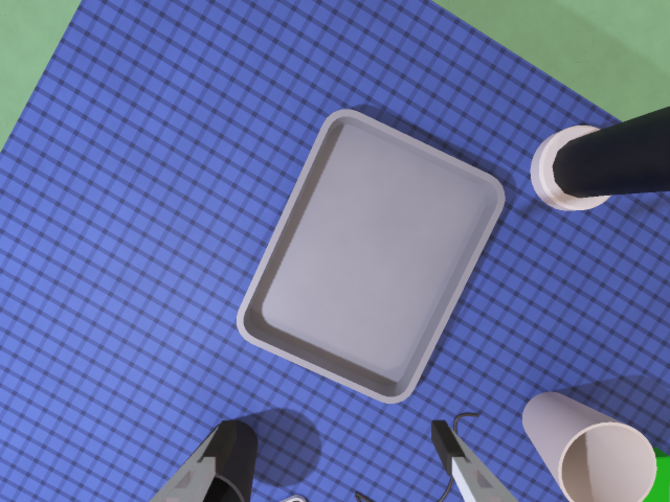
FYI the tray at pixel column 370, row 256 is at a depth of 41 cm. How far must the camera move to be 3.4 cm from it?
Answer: That comes to 37.6 cm.
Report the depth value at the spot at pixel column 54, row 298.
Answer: The depth is 41.4 cm.
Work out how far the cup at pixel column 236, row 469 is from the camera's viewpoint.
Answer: The depth is 34 cm.
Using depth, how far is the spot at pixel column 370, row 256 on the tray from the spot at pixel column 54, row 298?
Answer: Straight line: 35.7 cm.
